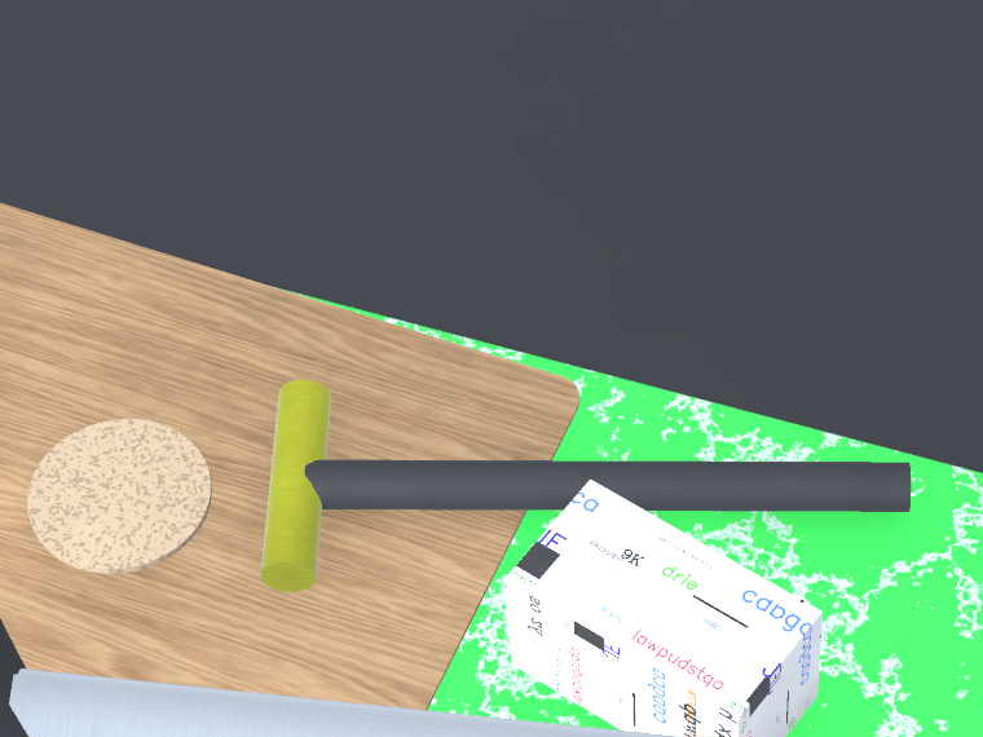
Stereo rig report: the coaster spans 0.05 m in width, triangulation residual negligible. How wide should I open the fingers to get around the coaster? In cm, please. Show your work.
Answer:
True span ≈ 5.0 cm (given)
There's nothing to calculate: the width is 5.0 cm.
